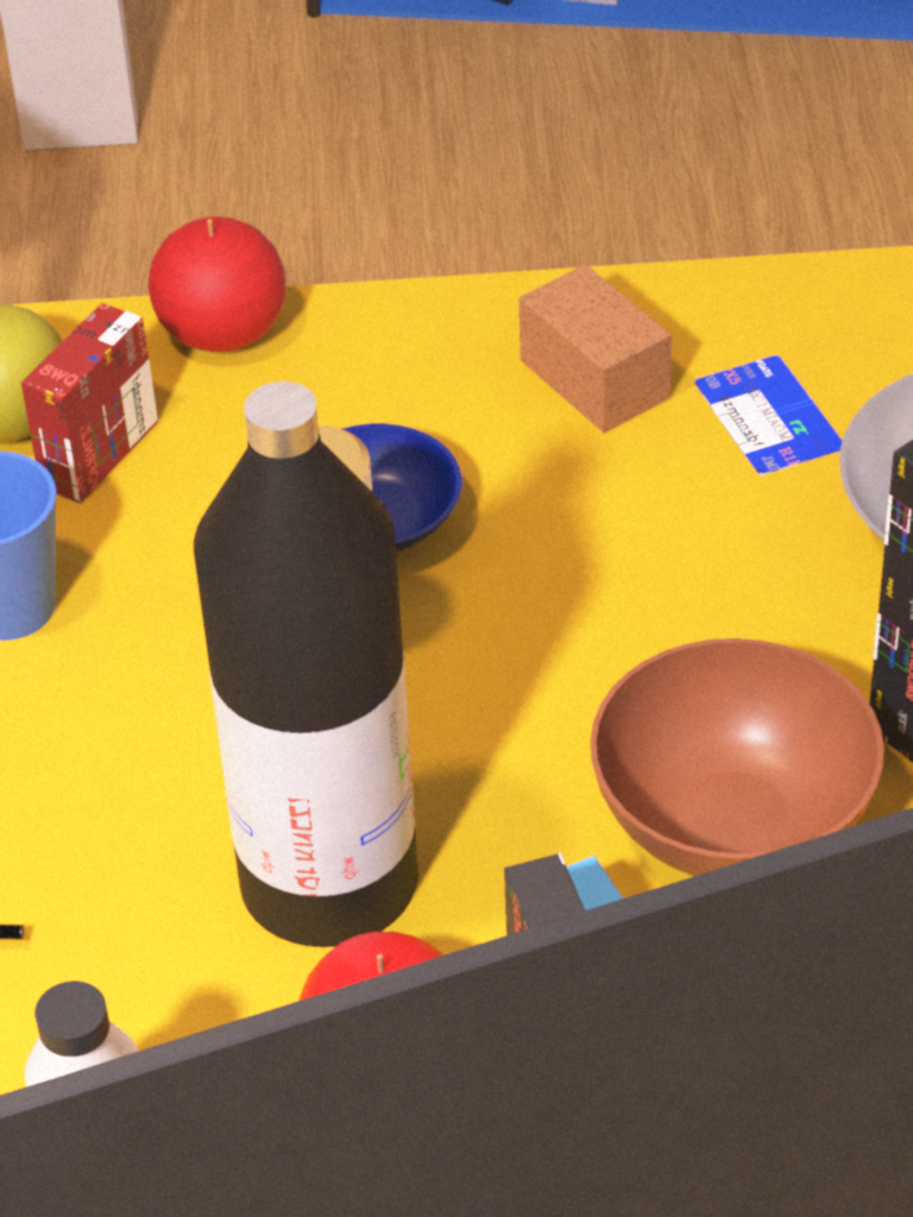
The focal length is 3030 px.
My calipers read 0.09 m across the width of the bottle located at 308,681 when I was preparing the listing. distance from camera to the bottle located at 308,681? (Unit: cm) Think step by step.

Physical span = 9.0 cm (given)
Edge pixels: (209, 671), (403, 657)
Apparent span = √((403 − 209)² + (671 − 657)²) = 195 px
Distance from the camera = focal length × physical span / apparent span = 3030 × 9.0 / 195 = 139.8 cm
